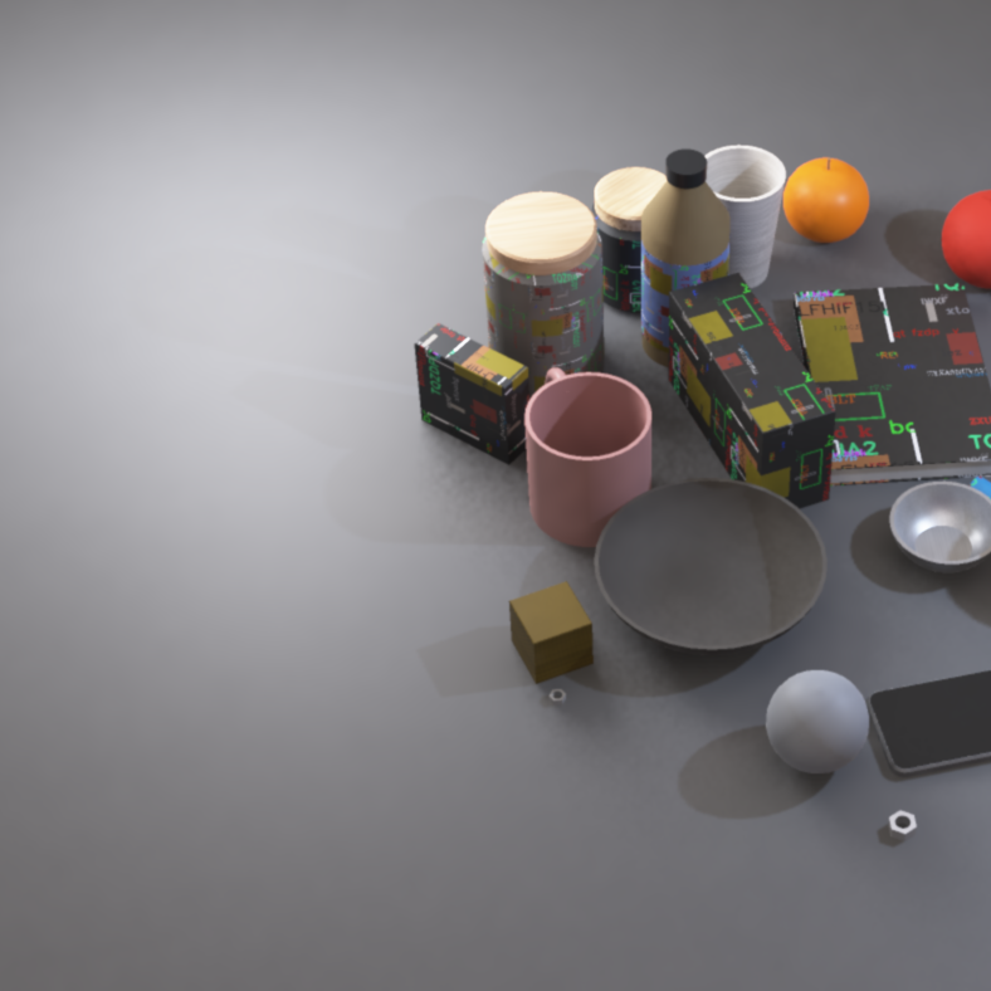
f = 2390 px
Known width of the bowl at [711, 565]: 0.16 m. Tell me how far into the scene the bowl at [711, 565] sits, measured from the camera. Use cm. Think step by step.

Physical size = 16.0 cm (given)
Edge pixels: (595, 566), (826, 566)
Apparent size = 826 − 595 = 231 px
Distance = focal length × physical size ÷ apparent size = 2390 × 16.0 ÷ 231 = 165.5 cm
